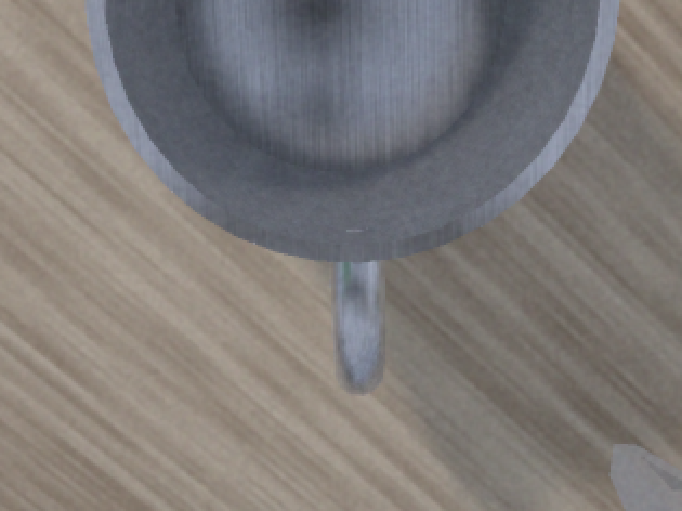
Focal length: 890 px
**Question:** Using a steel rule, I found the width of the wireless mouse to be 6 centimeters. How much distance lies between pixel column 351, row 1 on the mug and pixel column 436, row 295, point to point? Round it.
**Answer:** It's about 8 centimeters.

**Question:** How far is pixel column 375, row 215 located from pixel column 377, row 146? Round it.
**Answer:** I get 5 centimeters.

